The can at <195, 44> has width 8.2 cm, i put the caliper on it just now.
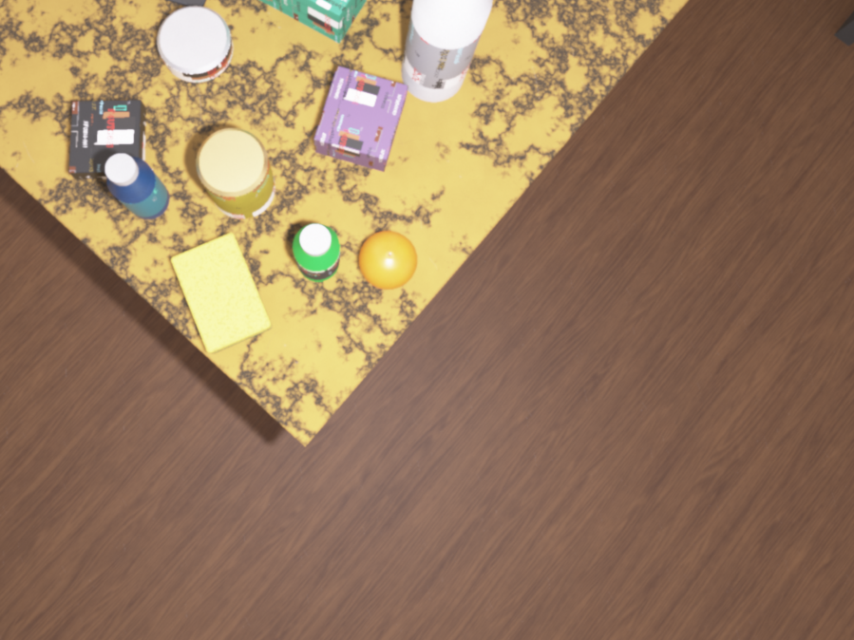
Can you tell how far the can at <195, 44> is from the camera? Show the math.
Physical size = 8.2 cm (your figure)
Opposite edges: (163, 60), (228, 27)
Size in the image = sqrt((228 - 163)**2 + (60 - 27)**2) = 73 px
Focal length ~ 840 px
Distance from the camera = focal length * physical size / size in the image = 840 * 8.2 / 73 = 94.4 cm
